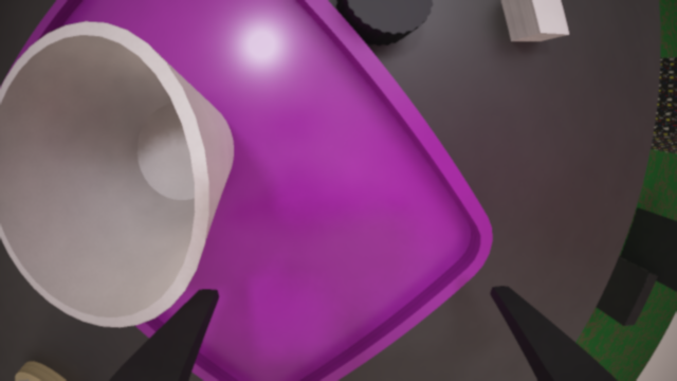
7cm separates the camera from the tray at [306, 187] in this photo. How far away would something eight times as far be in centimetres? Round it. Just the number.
56
